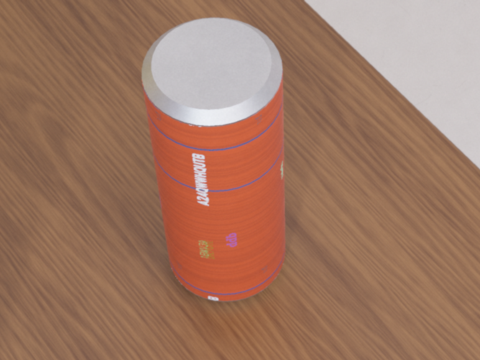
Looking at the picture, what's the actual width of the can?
~5.2 cm
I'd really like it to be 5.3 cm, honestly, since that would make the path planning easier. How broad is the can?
~5.2 cm
